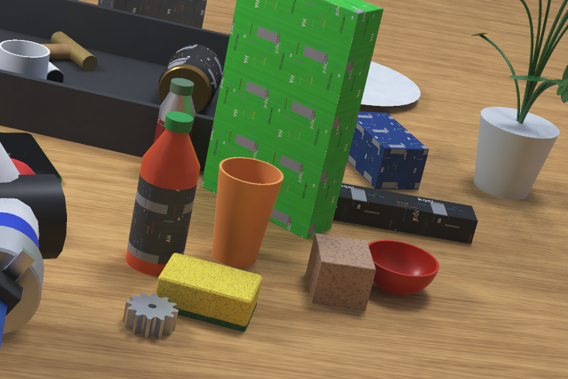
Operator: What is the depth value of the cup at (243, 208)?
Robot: 4.7 ft.
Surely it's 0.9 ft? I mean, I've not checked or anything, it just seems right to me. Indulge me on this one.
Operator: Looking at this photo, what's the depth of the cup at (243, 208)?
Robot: 4.7 ft.
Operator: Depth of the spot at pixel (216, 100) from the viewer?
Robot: 6.4 ft.
